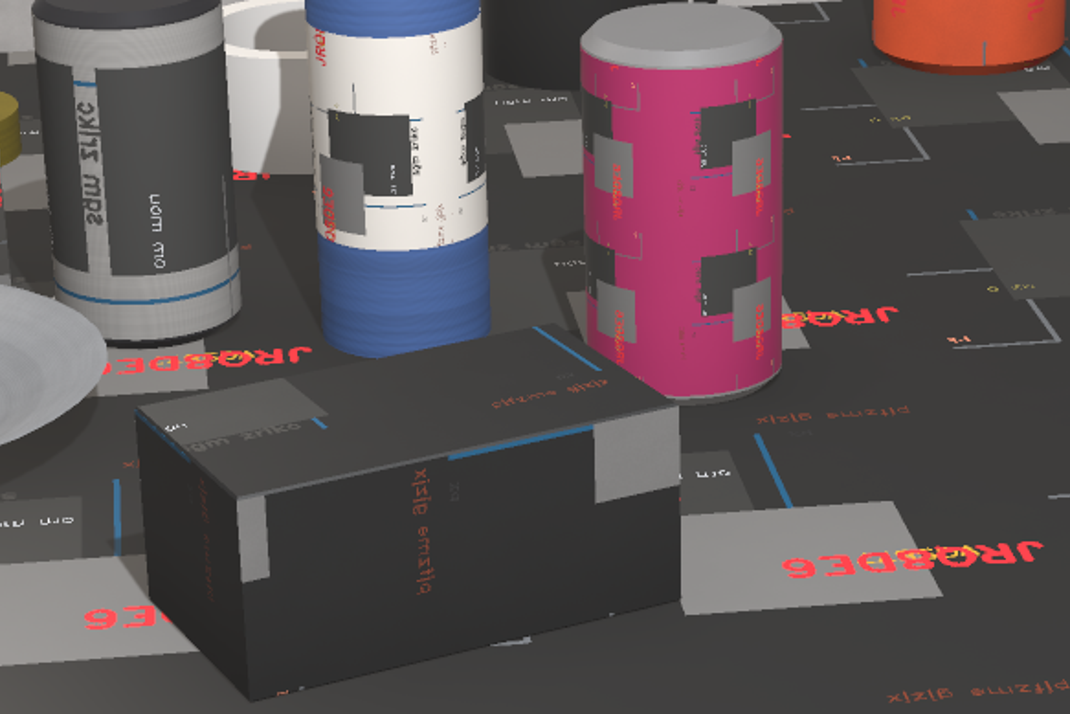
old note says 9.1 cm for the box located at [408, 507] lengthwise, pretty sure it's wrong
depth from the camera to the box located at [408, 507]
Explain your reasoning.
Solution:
True size: about 15.9 cm
Edges: (148, 563), (678, 456)
Size in pixels = sqrt((678 - 148)^2 + (563 - 456)^2) = 541 px
Focal length: about 3560 px
Depth = focal length * true size / size in pixels = 3560 * 15.9 / 541 = 104.6 cm
